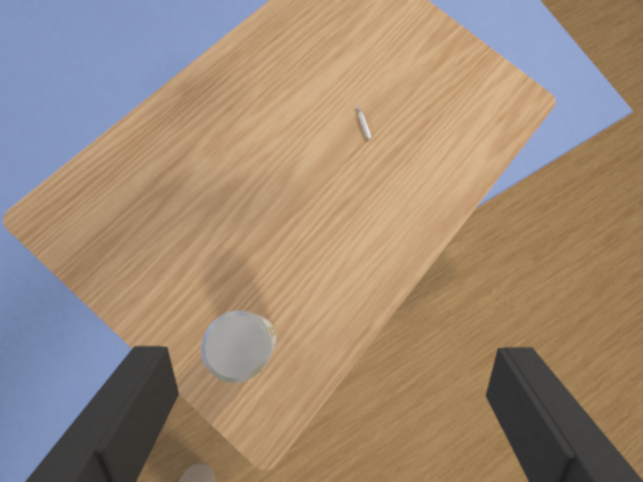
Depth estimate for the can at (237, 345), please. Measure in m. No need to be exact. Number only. 0.26
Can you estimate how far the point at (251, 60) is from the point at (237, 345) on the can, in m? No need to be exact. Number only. 0.39
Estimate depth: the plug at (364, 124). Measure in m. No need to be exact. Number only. 0.46
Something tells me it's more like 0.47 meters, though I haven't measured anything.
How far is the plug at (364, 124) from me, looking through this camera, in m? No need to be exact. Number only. 0.46
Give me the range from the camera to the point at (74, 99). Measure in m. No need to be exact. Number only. 0.44
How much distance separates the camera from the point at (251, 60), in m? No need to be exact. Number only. 0.48
